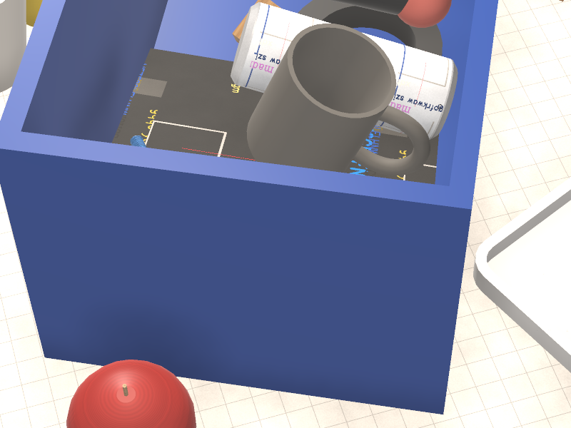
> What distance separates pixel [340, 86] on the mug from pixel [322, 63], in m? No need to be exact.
0.02 m
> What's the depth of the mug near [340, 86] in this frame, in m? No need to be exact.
0.97 m
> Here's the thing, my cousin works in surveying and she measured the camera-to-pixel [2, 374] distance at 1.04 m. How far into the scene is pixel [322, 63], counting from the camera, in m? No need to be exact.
0.96 m
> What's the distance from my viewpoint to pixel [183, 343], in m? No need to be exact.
1 m
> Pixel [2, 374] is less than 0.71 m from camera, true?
nope
